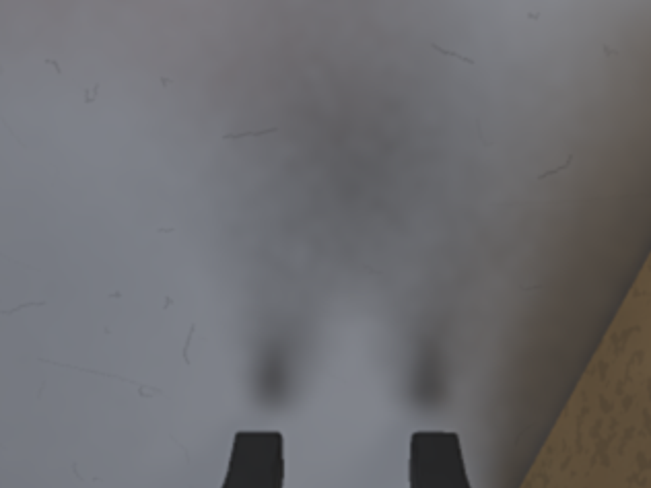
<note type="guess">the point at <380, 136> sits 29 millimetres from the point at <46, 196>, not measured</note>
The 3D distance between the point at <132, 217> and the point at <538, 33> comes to 63 millimetres.
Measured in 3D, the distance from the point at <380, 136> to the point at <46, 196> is 50 millimetres.
